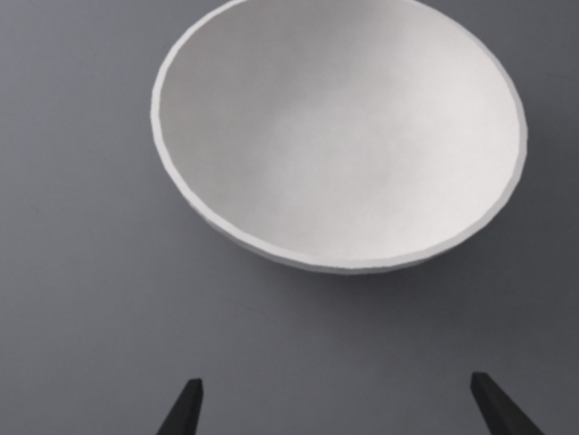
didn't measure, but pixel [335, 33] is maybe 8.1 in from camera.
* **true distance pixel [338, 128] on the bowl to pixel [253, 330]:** 4.2 in
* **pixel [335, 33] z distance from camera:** 9.3 in
